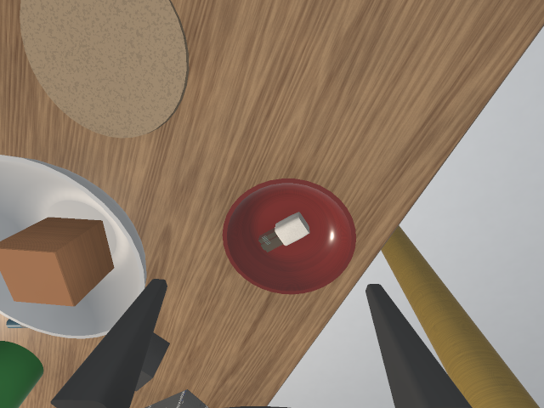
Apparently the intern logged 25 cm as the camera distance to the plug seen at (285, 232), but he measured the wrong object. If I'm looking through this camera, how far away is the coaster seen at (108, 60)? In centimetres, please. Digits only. 15.9
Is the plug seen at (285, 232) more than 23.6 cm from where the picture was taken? no
